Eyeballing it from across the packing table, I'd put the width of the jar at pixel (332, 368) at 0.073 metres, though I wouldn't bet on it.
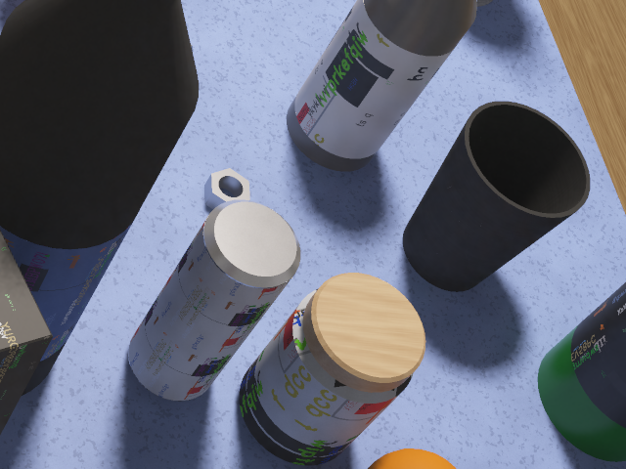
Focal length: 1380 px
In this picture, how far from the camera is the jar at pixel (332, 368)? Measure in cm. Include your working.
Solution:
Actual size ≈ 7.1 cm
Endpoints: (284, 322), (378, 415)
Size in the image = sqrt((378 - 284)^2 + (415 - 322)^2) = 132 px
Distance from the camera = focal length * actual size / size in the image = 1380 * 7.1 / 132 = 74.2 cm
